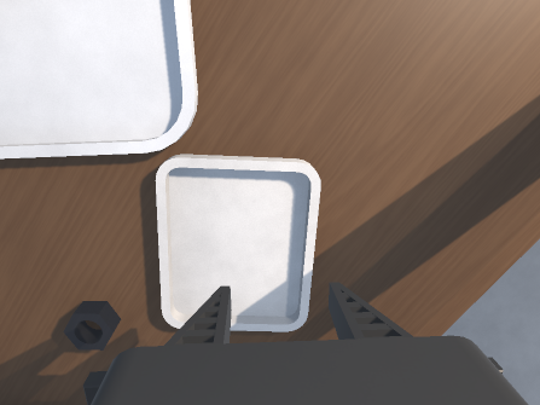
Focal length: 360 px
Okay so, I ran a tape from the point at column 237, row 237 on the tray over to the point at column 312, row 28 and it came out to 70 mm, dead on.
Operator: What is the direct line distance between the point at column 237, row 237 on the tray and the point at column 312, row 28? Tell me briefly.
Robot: You said it's 70 mm.
